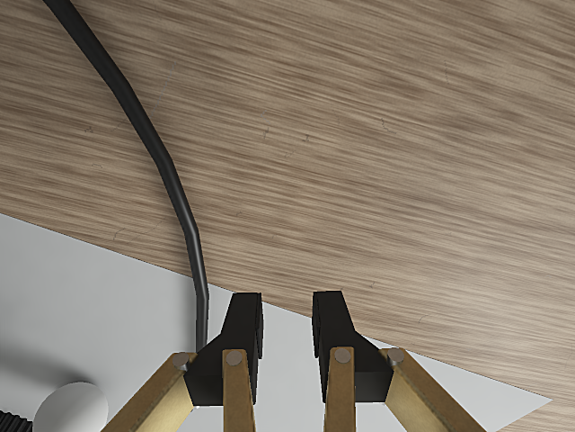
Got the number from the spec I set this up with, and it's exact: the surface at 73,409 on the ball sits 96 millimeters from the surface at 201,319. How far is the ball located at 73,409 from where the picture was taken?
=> The camera is 190 millimeters from the ball located at 73,409.
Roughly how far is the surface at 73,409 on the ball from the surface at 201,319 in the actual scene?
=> You said it's 96 millimeters.
